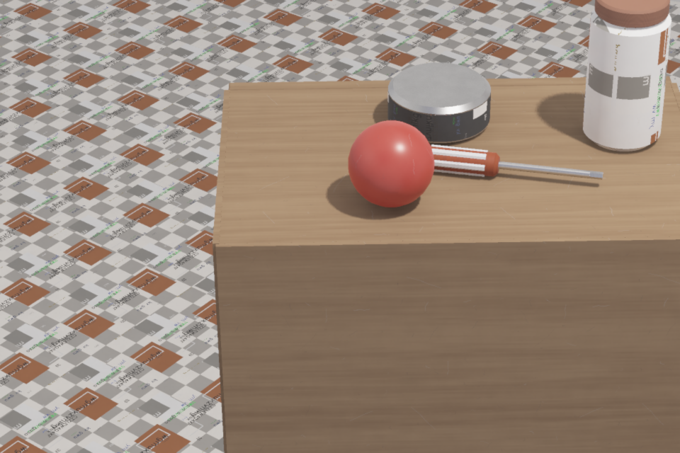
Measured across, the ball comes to 0.2 ft.
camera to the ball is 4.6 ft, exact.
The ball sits 4.6 ft from the camera.
